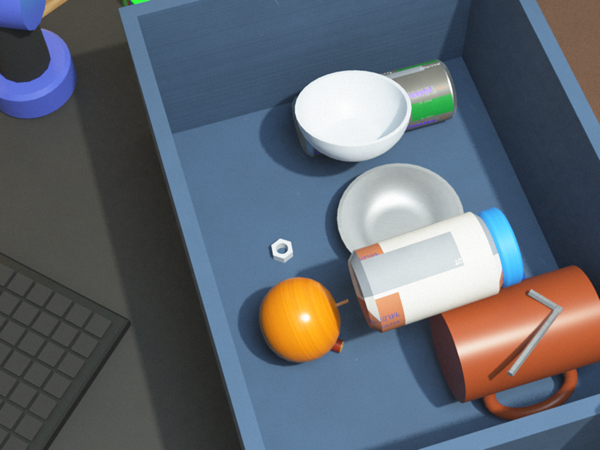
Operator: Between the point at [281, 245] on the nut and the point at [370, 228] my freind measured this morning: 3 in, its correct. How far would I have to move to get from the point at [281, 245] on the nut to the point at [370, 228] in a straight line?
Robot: 3 in
